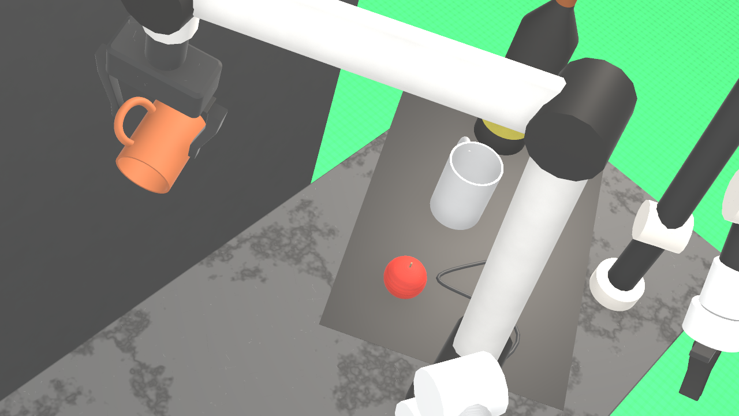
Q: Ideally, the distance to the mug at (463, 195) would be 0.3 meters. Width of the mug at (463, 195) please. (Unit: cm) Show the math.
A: Distance ≈ 141.1 cm
Edge pixels: (441, 173), (490, 198)
Size in the image = √((490 - 441)² + (198 - 173)²) = 55 px
Focal length ≈ 980 px
Real size = distance × size in the image / focal length = 141.1 × 55 / 980 = 7.9 cm
